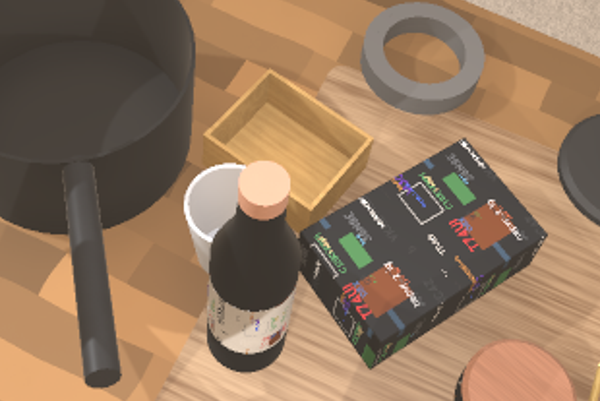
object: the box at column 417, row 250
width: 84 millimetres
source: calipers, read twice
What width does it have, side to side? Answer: 84 millimetres
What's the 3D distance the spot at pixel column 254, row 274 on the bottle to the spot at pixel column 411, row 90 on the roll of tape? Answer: 233 millimetres
